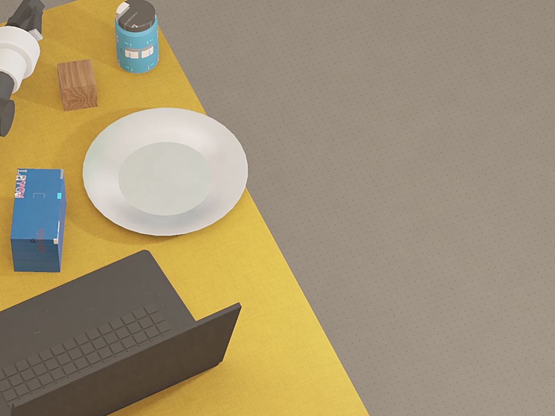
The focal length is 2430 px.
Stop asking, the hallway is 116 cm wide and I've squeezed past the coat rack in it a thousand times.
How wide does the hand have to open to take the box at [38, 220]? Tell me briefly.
roughly 8 cm
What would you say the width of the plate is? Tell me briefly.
Close to 25 cm.
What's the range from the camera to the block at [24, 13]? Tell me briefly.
About 371 cm.
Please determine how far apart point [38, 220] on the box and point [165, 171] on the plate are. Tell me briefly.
approx 25 cm
